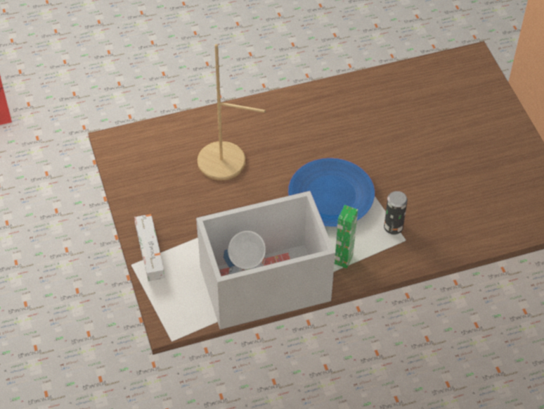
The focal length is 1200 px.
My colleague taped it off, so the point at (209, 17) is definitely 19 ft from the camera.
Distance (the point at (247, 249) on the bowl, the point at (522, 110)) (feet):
4
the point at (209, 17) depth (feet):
19
